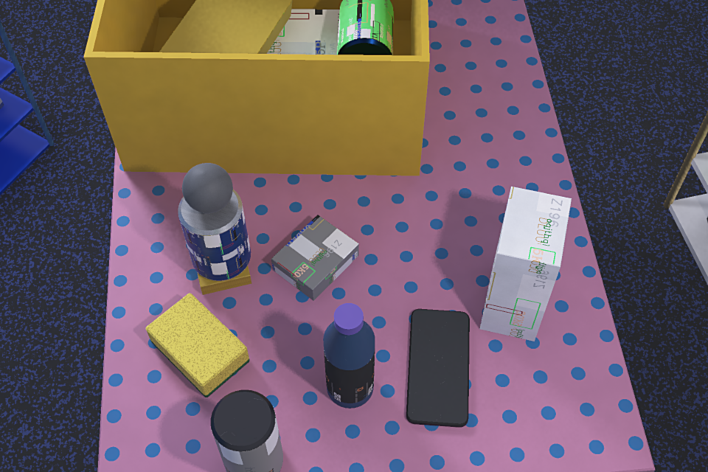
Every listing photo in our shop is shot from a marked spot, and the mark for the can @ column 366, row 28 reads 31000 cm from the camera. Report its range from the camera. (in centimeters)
I think there's been a mix-up: it looks like 120.8 cm, not 31000 cm.
